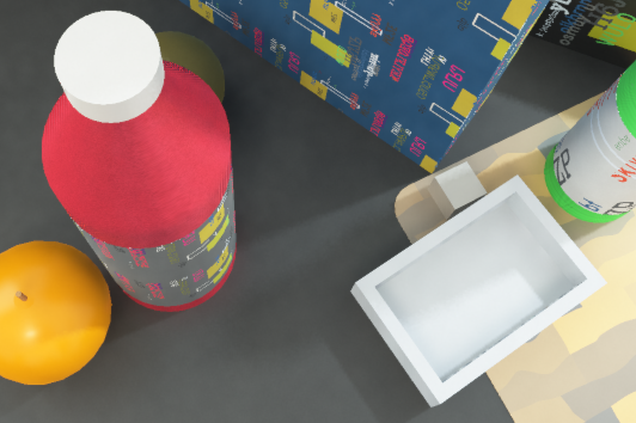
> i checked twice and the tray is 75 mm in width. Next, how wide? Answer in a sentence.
It's 75 mm.
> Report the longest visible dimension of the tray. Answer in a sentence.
It's 120 mm long.
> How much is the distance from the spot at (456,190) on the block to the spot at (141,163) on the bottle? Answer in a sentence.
It comes to 245 mm.
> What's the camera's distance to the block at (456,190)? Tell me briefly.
Depth: 473 mm.
